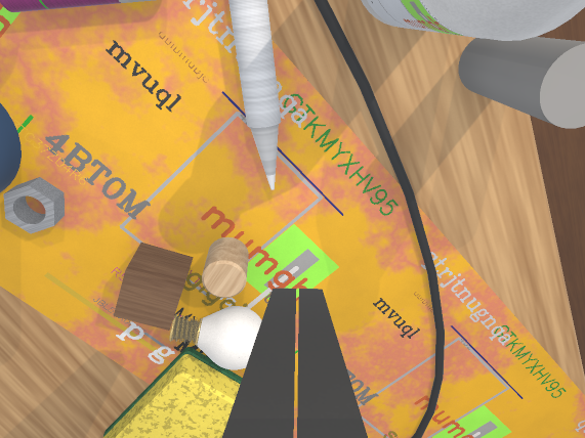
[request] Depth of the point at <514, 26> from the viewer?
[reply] 11.5 cm
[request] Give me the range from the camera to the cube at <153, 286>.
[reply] 24.6 cm
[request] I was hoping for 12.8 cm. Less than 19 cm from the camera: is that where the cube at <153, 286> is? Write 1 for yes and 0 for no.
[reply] 0
